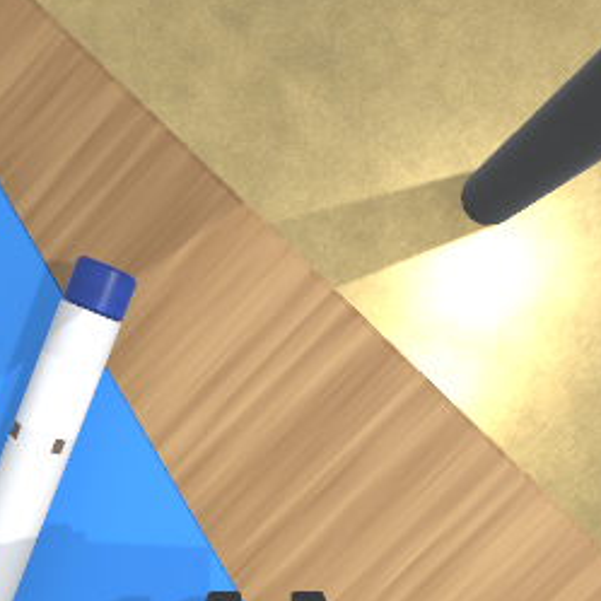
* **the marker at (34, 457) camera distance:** 5 inches.
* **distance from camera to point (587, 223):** 38 inches.
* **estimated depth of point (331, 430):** 5.9 inches.
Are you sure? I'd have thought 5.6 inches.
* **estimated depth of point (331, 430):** 5.9 inches.
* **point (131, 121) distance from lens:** 6.2 inches.
